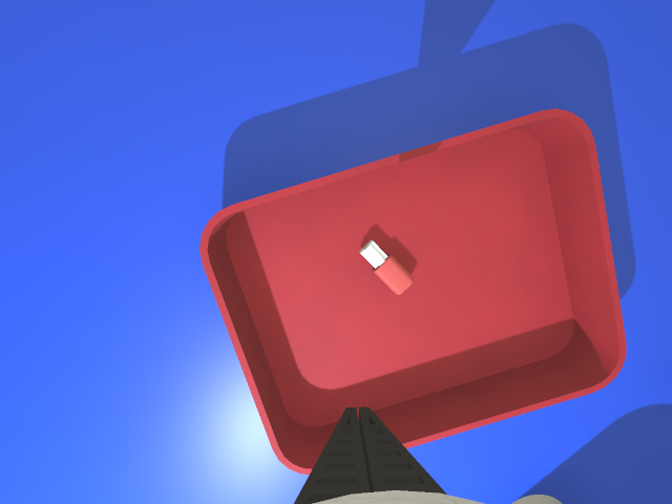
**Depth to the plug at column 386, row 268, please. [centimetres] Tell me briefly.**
Around 23.5 cm.

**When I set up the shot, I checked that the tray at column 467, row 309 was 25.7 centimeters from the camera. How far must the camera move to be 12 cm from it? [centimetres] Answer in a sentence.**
That would be 13.7 cm.

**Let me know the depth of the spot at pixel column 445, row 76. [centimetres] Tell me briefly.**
Depth: 23.1 cm.

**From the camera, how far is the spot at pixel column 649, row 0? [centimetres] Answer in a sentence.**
The camera is 22.9 cm from the spot at pixel column 649, row 0.

